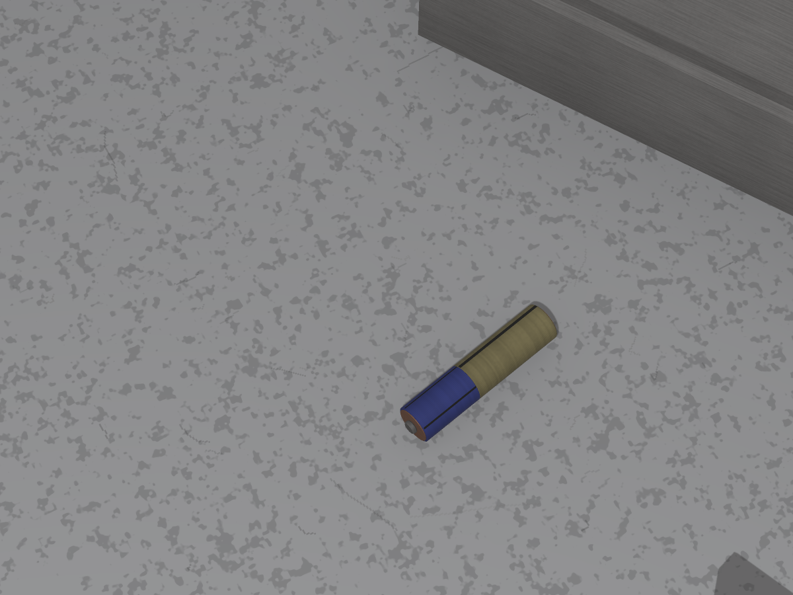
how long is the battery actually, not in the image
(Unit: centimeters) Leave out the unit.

4.6

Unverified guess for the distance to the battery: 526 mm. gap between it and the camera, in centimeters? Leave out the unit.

54.4

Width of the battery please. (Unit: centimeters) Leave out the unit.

1

